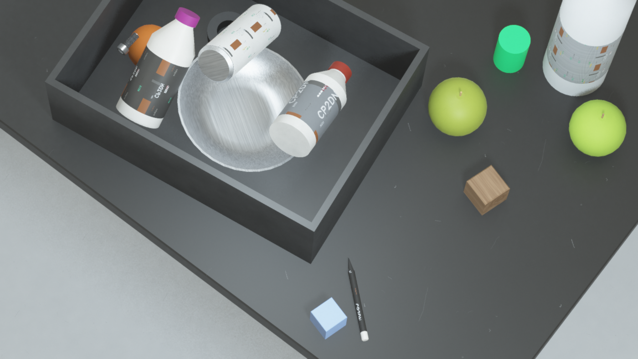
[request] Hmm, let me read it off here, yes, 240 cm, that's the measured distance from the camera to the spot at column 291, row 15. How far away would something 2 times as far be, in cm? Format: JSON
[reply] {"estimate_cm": 480}
